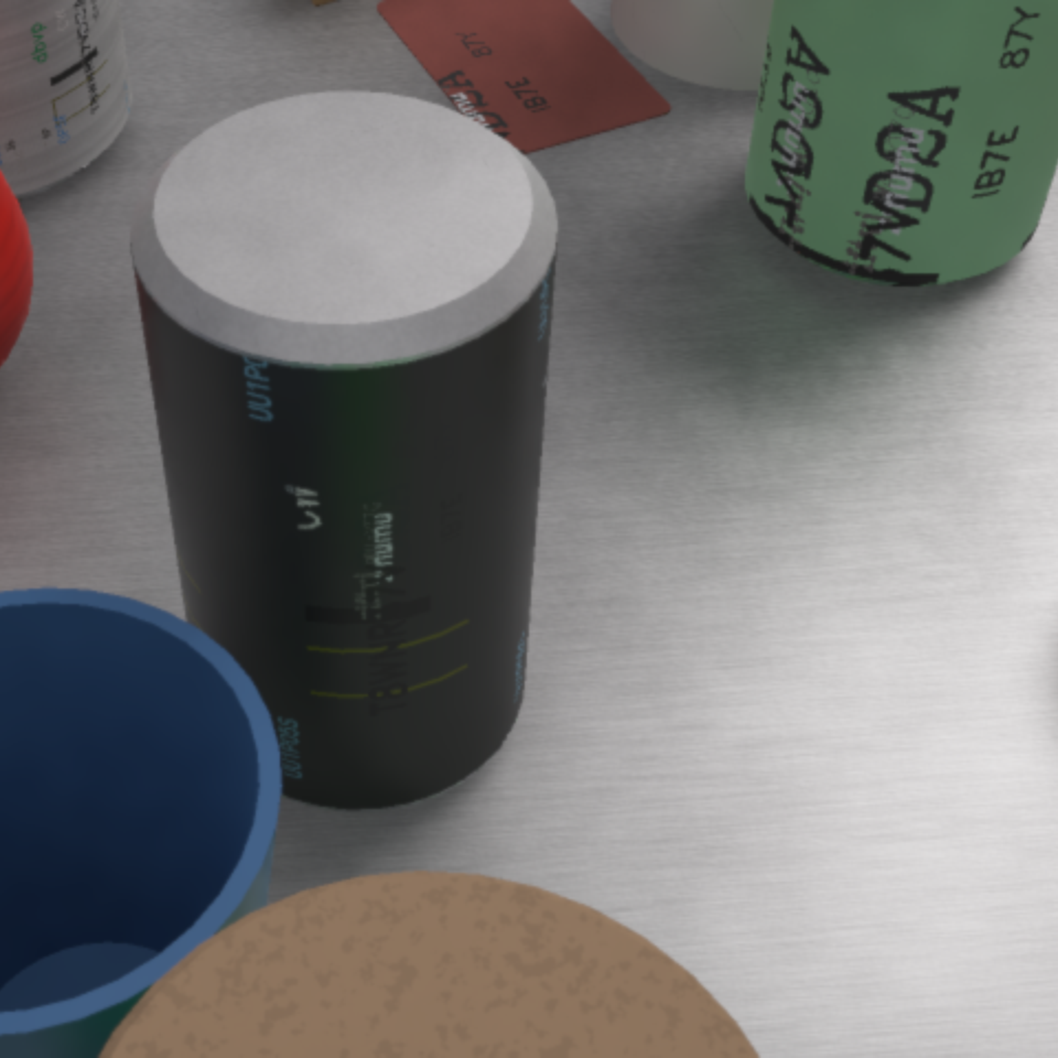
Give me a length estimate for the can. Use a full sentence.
Along its longest axis, the can measures 13.1 cm.
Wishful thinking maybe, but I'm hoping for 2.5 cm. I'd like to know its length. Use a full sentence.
Along its longest axis, the can measures 13.1 cm.
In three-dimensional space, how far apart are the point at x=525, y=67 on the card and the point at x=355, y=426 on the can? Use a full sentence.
In the real scene, the point at x=525, y=67 on the card and the point at x=355, y=426 on the can are separated by 27.8 cm, point to point.
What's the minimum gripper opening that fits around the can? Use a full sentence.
Measured across, the can comes to 6.2 cm.
